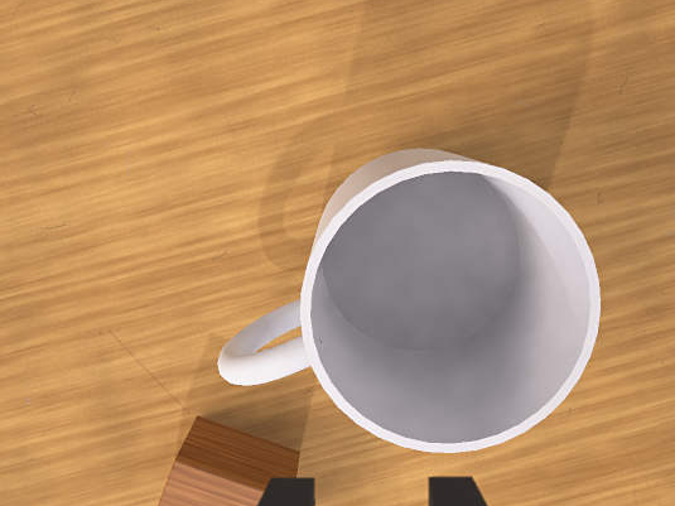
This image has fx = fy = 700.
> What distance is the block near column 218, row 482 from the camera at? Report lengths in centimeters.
about 26.8 cm
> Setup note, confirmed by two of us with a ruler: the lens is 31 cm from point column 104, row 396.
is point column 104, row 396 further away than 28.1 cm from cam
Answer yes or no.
yes
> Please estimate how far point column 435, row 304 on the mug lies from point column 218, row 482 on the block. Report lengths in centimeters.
about 11.2 cm
